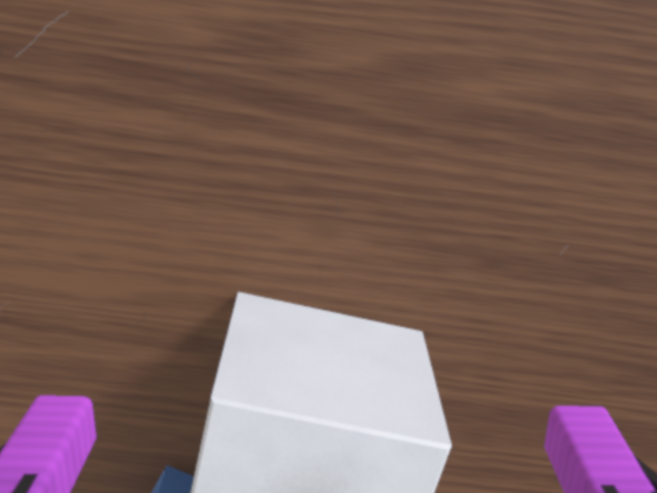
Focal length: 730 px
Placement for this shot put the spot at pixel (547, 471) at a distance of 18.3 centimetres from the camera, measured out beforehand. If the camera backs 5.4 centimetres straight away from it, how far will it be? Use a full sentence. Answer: That comes to 23.7 centimetres.
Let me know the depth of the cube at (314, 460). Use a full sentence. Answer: The cube at (314, 460) has a depth from the camera of 12.9 centimetres.
